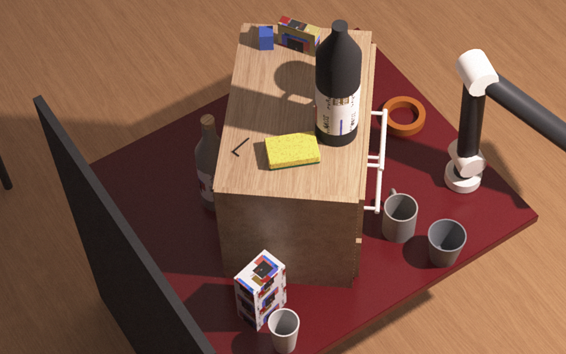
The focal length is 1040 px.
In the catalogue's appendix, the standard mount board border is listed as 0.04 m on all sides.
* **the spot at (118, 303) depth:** 2.7 m
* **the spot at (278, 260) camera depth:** 2.25 m
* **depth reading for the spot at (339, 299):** 2.3 m
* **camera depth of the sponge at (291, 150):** 2.08 m
